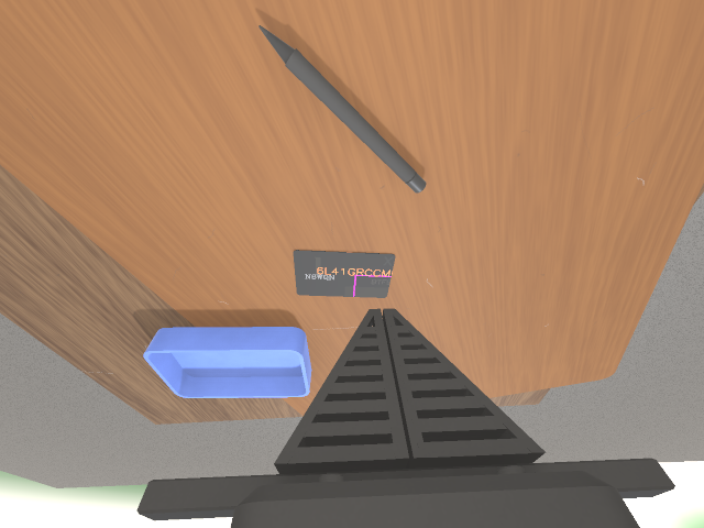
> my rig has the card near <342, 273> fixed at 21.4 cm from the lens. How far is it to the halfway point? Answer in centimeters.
10.7
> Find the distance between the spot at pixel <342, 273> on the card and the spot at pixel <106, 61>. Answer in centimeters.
16.7
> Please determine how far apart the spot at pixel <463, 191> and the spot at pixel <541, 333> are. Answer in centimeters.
18.5
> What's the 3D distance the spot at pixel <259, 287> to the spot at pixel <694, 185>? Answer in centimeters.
29.3
